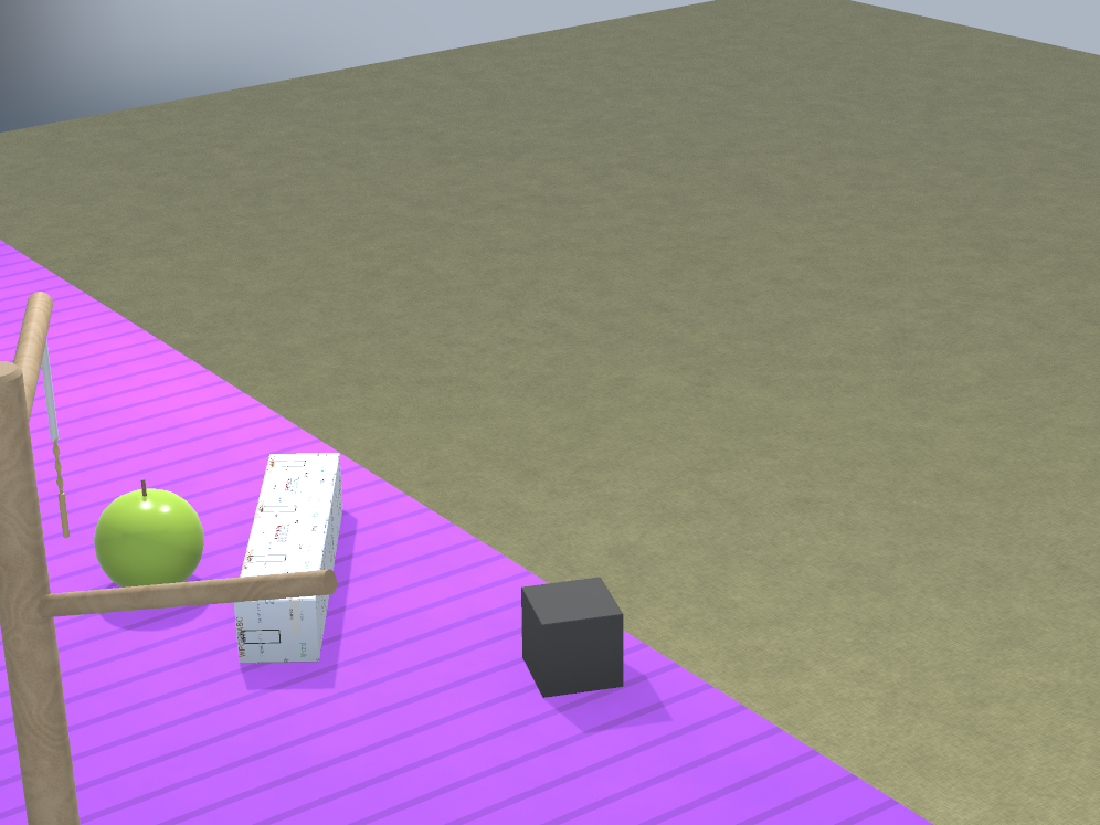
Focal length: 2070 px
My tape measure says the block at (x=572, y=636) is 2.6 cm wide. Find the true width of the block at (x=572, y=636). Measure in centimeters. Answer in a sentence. Measured across, the block at (x=572, y=636) comes to 2.6 cm.
